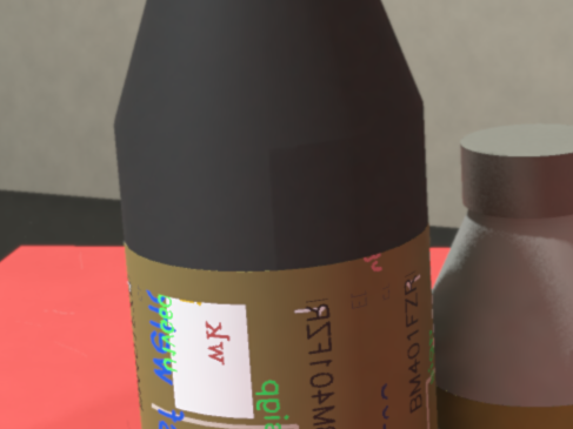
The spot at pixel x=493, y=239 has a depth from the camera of 34 cm.
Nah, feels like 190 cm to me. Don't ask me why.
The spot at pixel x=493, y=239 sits 34 cm from the camera.
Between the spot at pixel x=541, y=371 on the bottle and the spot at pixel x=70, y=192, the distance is 403.8 cm.
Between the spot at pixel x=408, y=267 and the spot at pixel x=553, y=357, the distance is 4.2 cm.
